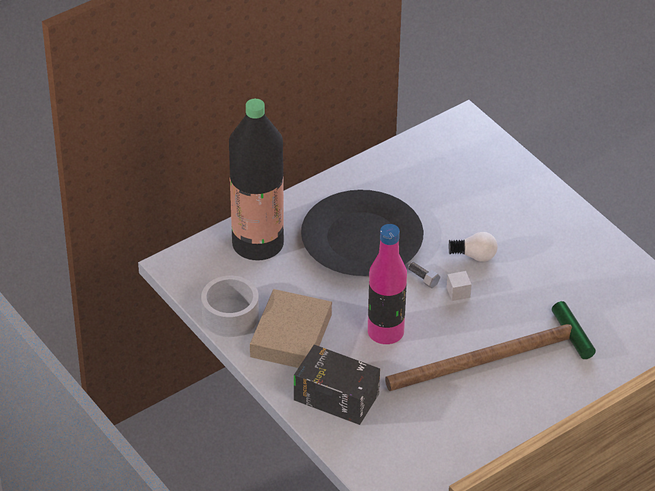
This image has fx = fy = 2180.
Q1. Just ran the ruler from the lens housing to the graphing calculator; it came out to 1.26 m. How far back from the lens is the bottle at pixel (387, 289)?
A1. Around 3.45 m

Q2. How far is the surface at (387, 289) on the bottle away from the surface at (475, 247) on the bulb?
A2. Around 0.26 m

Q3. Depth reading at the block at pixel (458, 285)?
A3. Around 3.6 m

